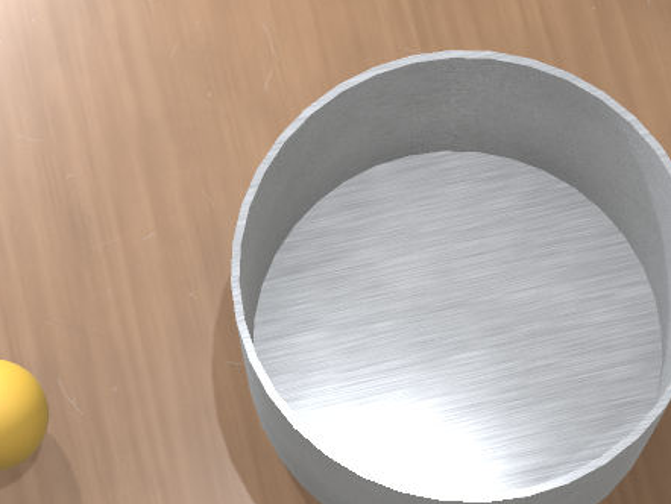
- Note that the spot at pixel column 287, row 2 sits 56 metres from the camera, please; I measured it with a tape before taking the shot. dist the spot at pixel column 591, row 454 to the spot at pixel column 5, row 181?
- 0.256 metres.
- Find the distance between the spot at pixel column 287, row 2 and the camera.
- It looks closer to 1.121 metres, so I'd double-check that 56 metres.
